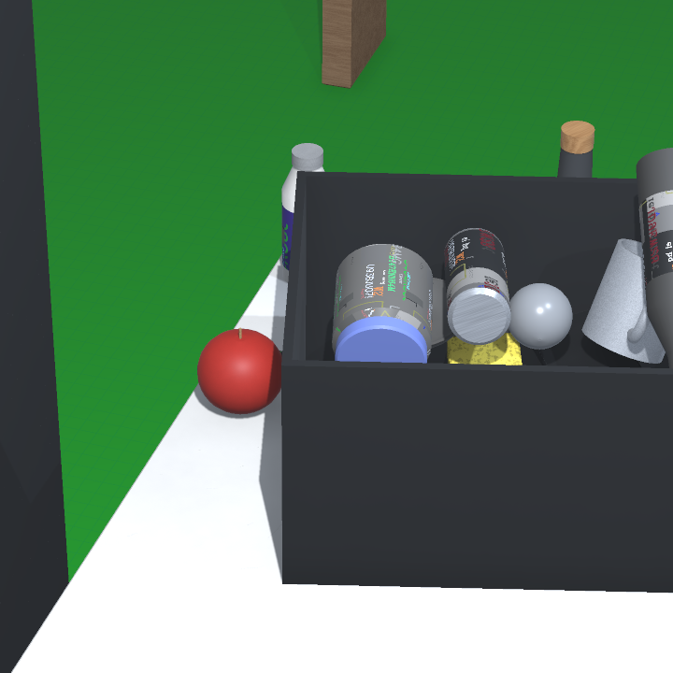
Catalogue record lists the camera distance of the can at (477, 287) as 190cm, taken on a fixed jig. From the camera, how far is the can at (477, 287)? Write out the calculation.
Depth ~ 190.0 cm, as given
No estimate is needed, so the answer is 190.0 cm.
